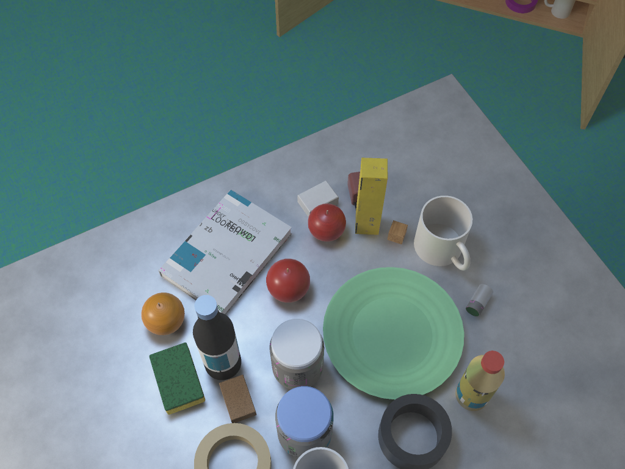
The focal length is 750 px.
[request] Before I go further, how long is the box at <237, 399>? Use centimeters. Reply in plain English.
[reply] The true length of the box at <237, 399>, not its pixel size, is 6.6 cm.
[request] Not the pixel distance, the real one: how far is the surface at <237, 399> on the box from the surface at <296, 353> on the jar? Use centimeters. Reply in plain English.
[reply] Measured in 3D, the distance from the surface at <237, 399> on the box to the surface at <296, 353> on the jar is 13.5 cm.
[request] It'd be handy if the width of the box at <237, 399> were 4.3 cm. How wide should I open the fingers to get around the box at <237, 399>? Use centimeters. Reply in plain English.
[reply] In reality, the box at <237, 399> is 4 cm wide.
